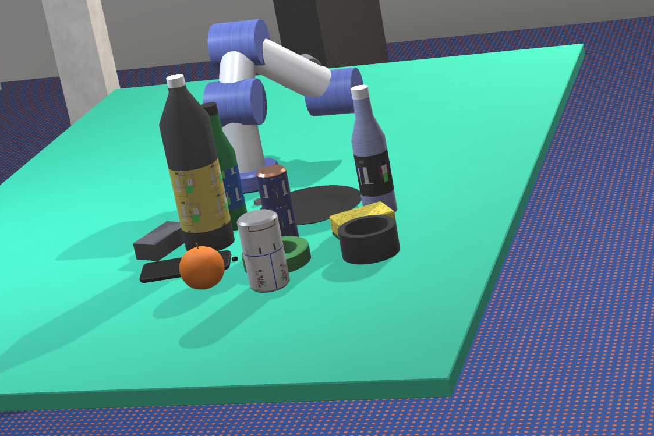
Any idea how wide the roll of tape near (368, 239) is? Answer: about 0.3 feet
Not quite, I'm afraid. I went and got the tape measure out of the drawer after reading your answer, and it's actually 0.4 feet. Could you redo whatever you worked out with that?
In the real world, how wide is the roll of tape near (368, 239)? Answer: 0.4 feet
